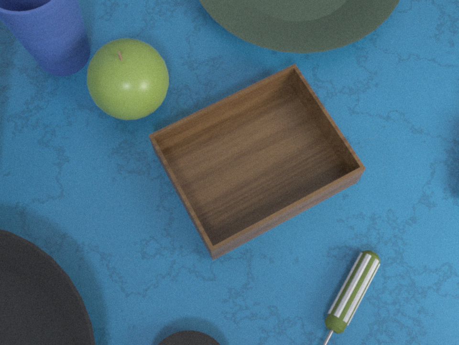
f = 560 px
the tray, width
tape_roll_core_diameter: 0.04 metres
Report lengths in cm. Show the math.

Distance ≈ 47.6 cm
Endpoints: (179, 198), (330, 116)
Apparent size = √((330 − 179)² + (198 − 116)²) = 172 px
Actual size = distance × apparent size / focal length = 47.6 × 172 / 560 = 14.6 cm
